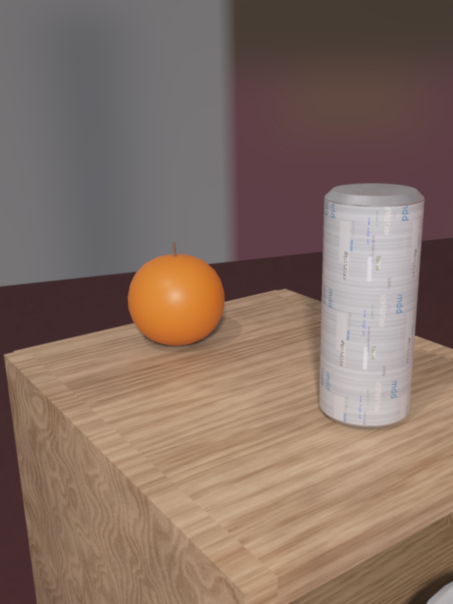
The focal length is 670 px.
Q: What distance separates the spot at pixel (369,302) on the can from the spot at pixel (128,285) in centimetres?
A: 444.6
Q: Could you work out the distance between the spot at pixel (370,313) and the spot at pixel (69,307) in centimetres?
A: 408.3
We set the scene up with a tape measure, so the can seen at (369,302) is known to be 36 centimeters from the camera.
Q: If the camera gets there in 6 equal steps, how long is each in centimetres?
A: 6
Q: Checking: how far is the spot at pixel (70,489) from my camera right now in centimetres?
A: 43.2
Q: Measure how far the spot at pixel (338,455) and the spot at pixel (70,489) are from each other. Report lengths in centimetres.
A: 17.9
